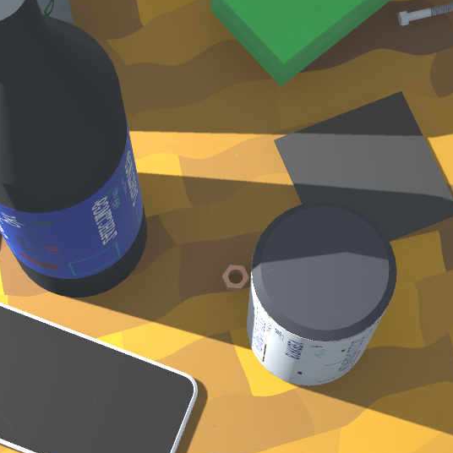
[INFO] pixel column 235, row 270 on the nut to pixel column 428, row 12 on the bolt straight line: 19.2 cm
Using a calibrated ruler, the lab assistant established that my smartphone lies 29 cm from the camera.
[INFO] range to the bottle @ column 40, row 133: 48.2 cm
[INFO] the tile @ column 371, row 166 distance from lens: 69.7 cm
